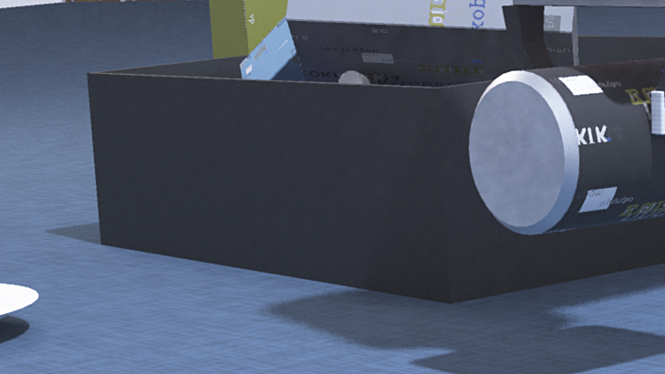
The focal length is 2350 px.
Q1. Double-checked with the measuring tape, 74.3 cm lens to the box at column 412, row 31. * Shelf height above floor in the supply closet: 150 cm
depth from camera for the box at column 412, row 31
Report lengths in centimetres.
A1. 74.3 cm

